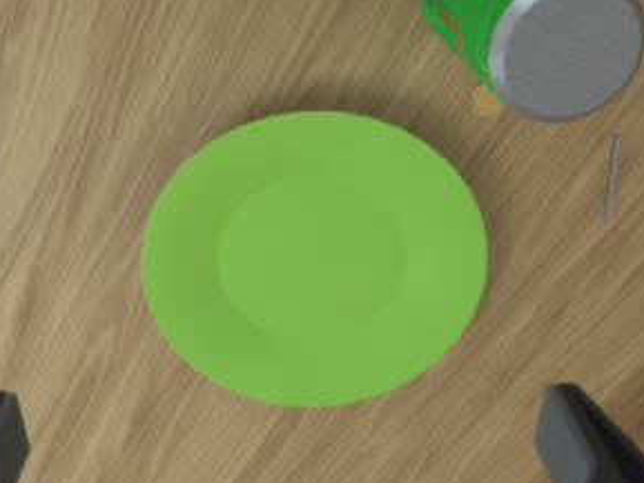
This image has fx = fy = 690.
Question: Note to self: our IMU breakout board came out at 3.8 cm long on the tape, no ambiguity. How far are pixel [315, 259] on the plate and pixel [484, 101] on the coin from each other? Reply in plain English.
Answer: In the real scene, pixel [315, 259] on the plate and pixel [484, 101] on the coin are separated by 13.4 cm, point to point.

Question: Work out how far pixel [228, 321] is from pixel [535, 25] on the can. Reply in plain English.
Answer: The segment joining pixel [535, 25] on the can and pixel [228, 321] has a length of 27.2 cm.

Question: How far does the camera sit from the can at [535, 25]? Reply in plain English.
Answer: The can at [535, 25] sits 23 cm from the camera.

